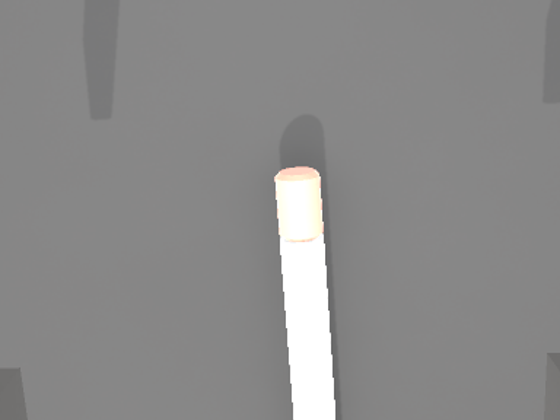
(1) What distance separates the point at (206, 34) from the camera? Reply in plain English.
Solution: 14.4 cm, roughly.
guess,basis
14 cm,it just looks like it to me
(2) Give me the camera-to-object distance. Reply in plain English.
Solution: I'd say 14.4 cm.
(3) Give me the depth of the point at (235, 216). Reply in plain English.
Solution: Roughly 15.5 cm from the viewpoint.
